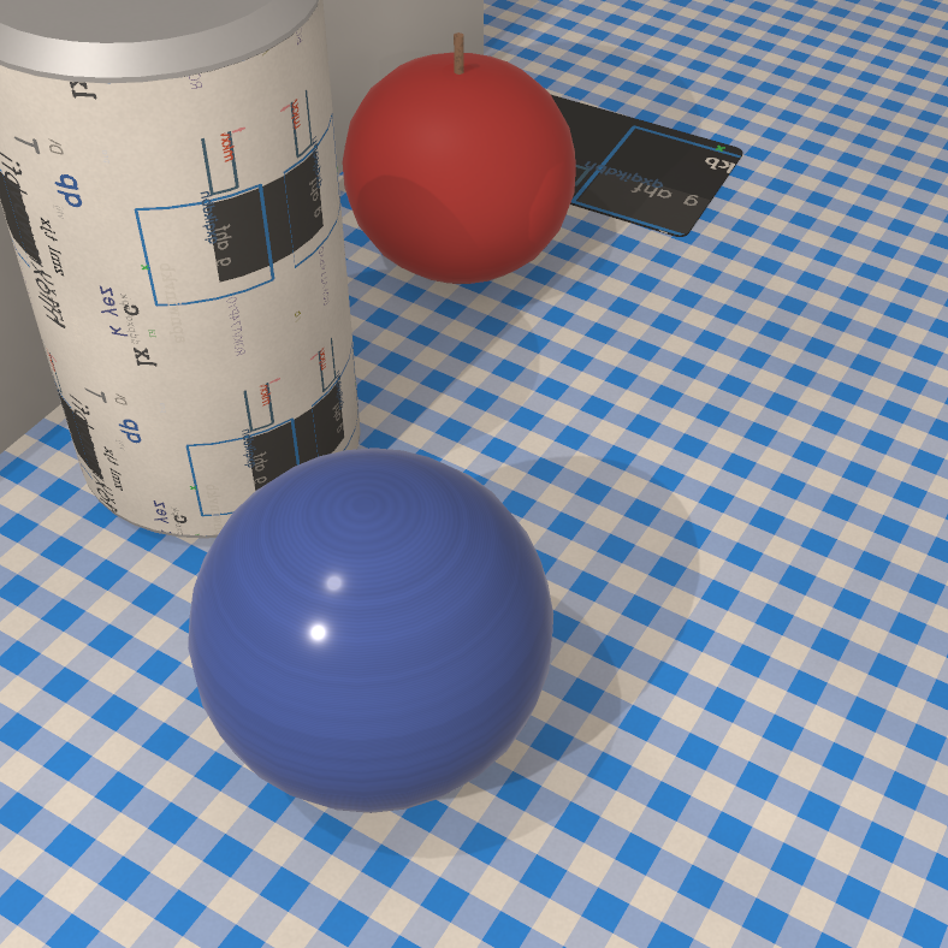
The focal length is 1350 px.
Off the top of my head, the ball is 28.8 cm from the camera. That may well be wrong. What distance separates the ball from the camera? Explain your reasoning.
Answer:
True size ≈ 6.3 cm
Edges: (191, 614), (550, 646)
Apparent size = √((550 − 191)² + (646 − 614)²) = 360 px
Distance = focal length × true size ÷ apparent size = 1350 × 6.3 ÷ 360 = 23.6 cm
